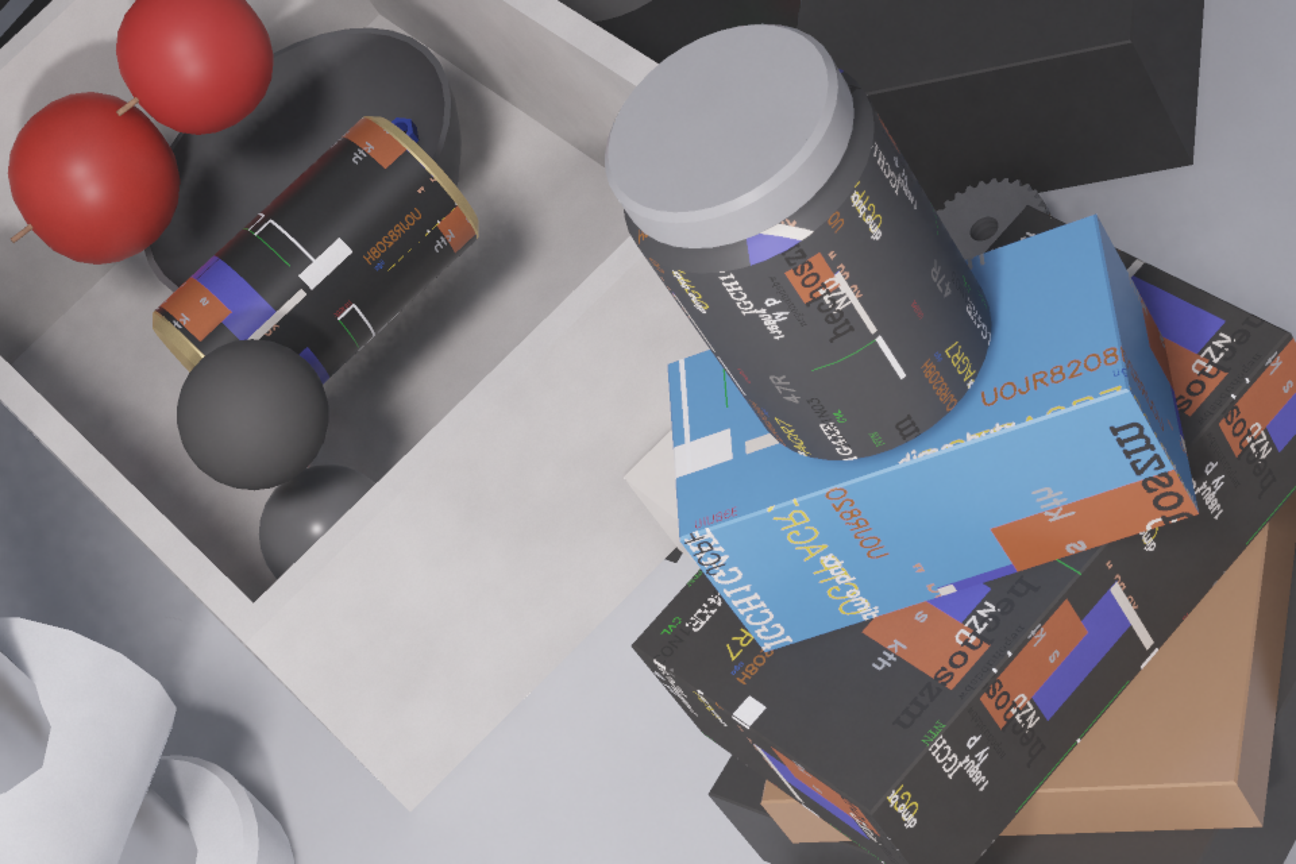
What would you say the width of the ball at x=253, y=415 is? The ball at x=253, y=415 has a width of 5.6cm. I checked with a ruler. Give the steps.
True size = 5.6 cm, as given
There's nothing to calculate: the width is 5.6 cm.
